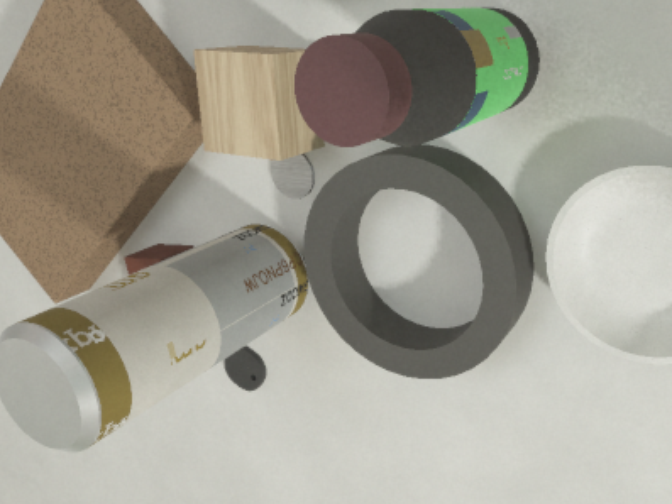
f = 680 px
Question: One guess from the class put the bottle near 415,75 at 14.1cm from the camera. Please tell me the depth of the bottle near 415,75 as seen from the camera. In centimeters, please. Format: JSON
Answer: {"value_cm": 19}

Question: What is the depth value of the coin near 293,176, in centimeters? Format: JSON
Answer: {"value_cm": 34.7}

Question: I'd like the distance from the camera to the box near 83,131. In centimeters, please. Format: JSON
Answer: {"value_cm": 38.4}

